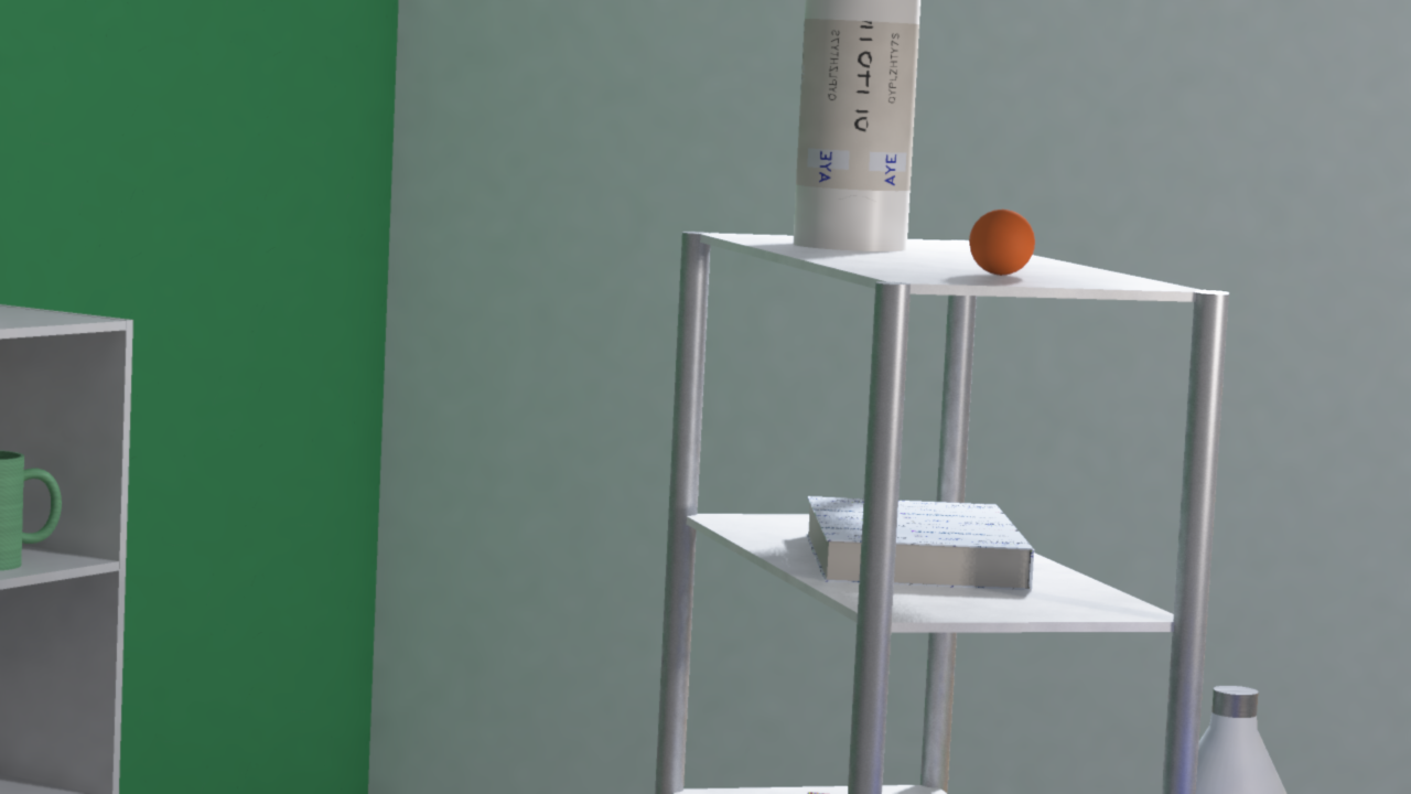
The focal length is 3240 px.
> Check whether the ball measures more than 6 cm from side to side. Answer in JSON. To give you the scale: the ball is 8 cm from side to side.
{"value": true}
